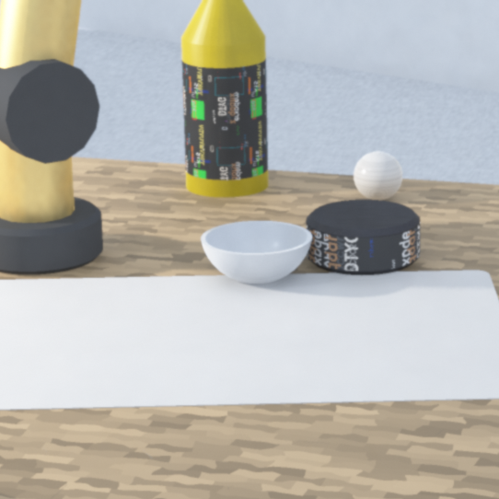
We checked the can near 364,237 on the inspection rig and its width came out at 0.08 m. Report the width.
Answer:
The can near 364,237 measures 0.08 m across.
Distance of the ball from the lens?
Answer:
The camera sees the ball at a depth of 1.65 m.
